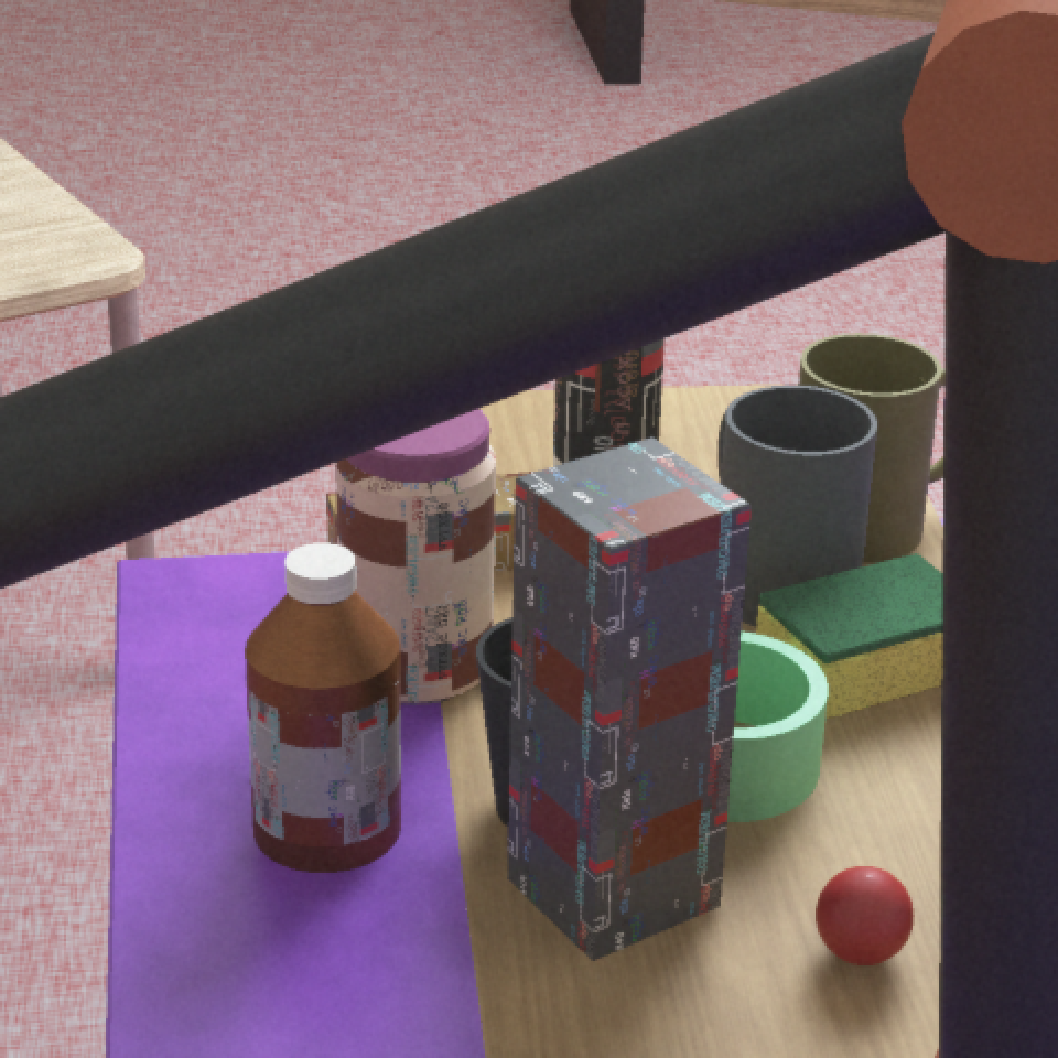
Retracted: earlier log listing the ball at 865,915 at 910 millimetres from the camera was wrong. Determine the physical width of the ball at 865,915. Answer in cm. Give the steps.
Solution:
Distance ≈ 103.4 cm
Edge pixels: (816, 915), (913, 915)
Span in the image = 913 - 816 = 97 px
Focal length ≈ 2410 px
True span = distance × span in the image / focal length = 103.4 × 97 / 2410 = 4.2 cm
